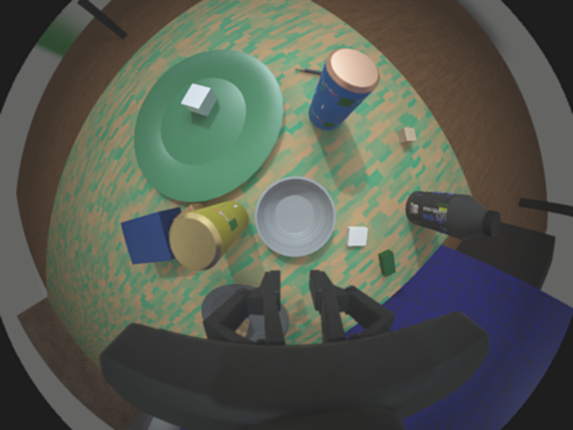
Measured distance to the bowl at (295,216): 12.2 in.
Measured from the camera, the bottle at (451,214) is 7.6 in away.
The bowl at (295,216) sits 12.2 in from the camera.
